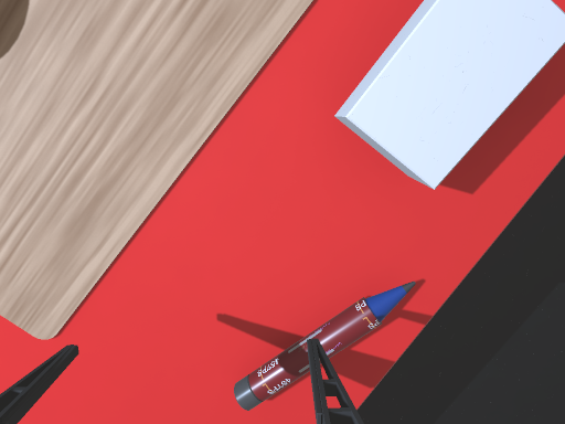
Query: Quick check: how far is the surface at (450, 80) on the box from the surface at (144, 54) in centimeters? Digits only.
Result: 14.3
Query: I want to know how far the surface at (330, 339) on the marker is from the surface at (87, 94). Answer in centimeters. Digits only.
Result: 18.3
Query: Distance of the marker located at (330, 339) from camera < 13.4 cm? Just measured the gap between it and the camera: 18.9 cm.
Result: No
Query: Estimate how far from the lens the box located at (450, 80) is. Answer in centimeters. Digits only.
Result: 13.8
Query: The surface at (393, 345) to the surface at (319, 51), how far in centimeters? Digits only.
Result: 15.9
